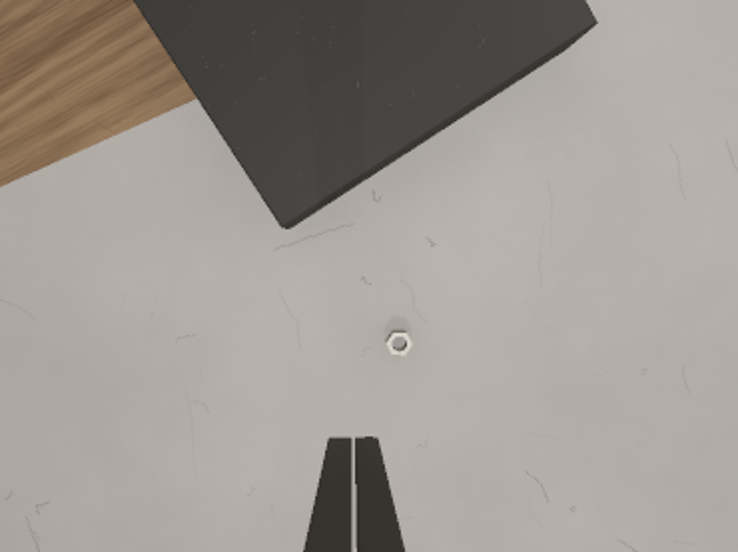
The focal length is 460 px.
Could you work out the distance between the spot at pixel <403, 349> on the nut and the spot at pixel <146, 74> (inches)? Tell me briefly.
6 inches
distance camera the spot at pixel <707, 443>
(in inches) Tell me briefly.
I'd say 8 inches.
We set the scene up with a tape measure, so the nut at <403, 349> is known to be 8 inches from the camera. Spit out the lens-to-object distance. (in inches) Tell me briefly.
No need to estimate: it's 8 inches.
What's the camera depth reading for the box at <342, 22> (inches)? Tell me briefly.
That's 7 inches.
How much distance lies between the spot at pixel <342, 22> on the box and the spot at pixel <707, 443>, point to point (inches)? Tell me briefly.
It comes to 10 inches.
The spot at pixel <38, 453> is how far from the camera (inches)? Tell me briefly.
8 inches.
